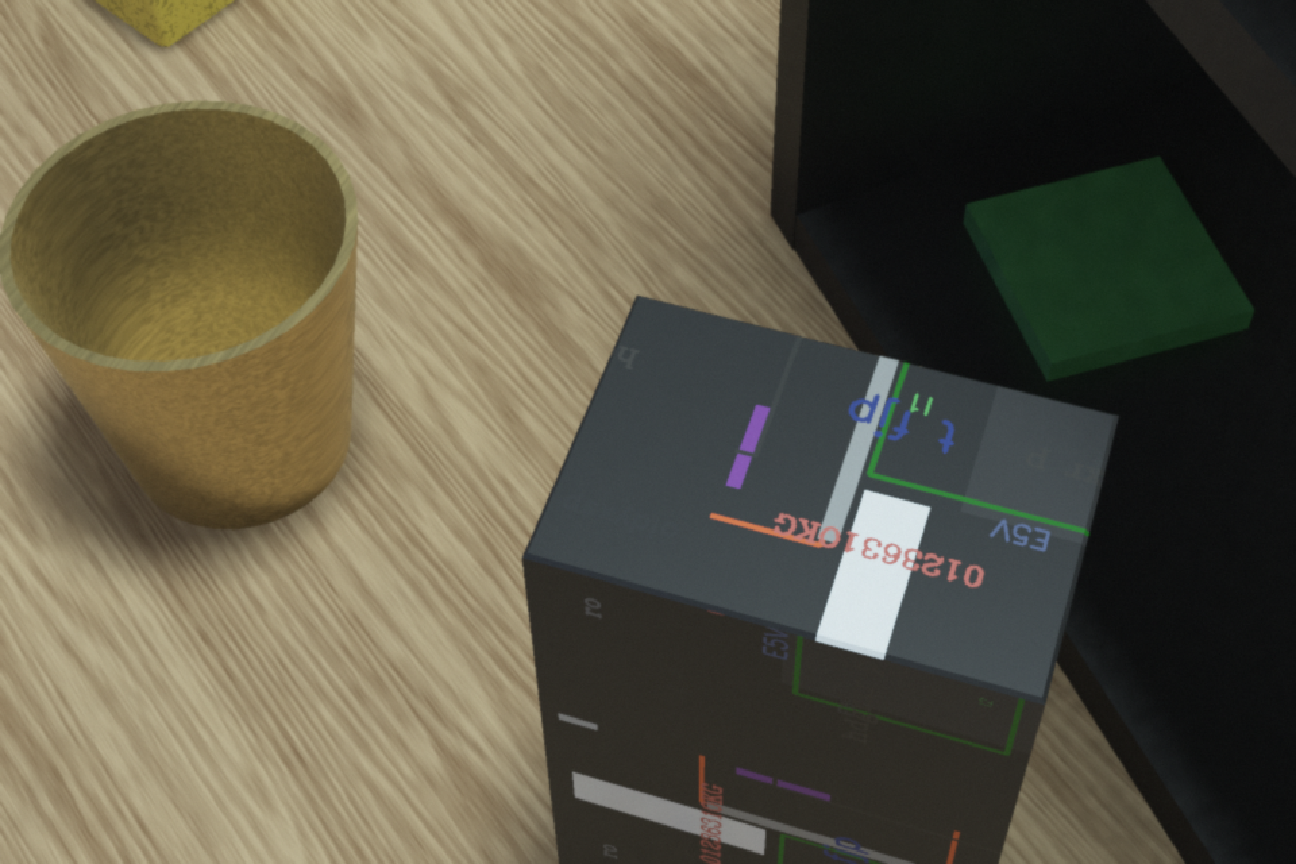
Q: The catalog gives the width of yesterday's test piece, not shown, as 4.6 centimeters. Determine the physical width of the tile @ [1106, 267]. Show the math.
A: Depth ≈ 59.4 cm
Edge pixels: (1002, 294), (1209, 239)
Size in the image = sqrt((1209 - 1002)^2 + (294 - 239)^2) = 214 px
Focal length ≈ 2080 px
Real size = depth * size in the image / focal length = 59.4 * 214 / 2080 = 6.1 cm
